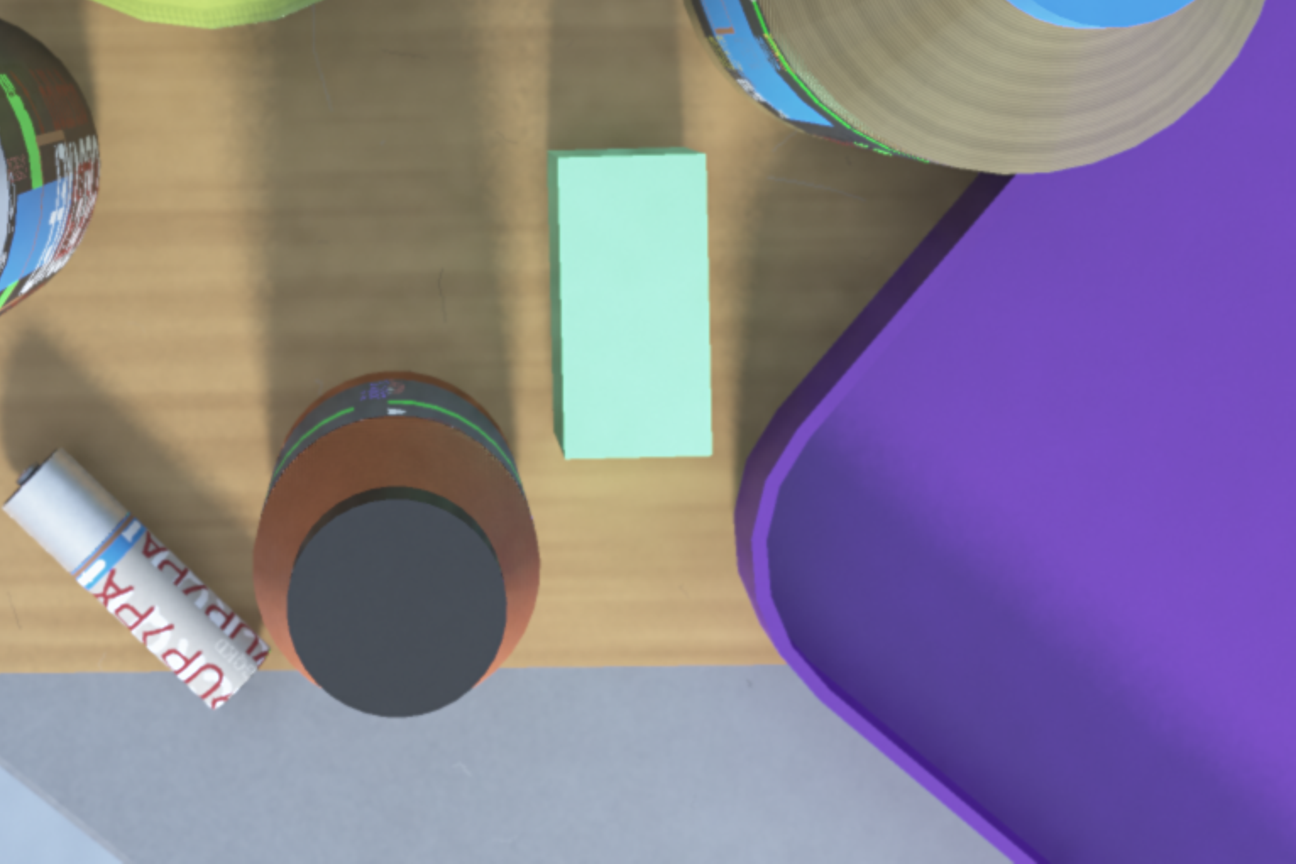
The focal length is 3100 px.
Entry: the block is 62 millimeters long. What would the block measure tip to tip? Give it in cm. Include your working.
Actual span ~ 6.2 cm (your figure)
Answer: 6.2 cm
